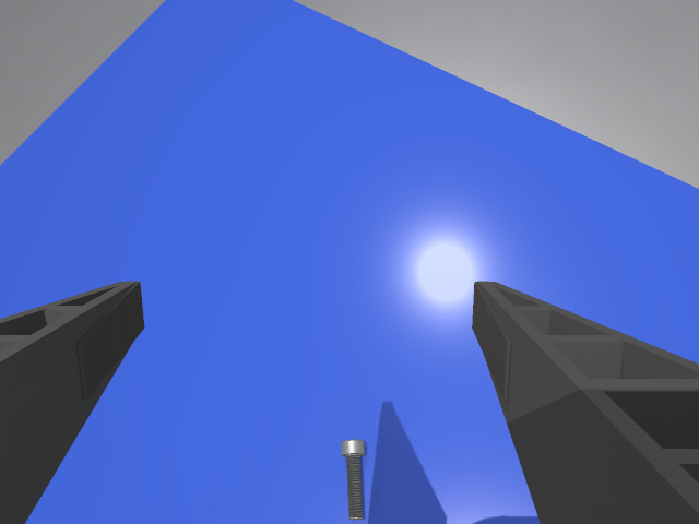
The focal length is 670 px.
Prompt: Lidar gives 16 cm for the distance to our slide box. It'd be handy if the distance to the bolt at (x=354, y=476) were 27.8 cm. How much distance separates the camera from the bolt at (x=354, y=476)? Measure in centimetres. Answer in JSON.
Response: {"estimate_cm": 35}

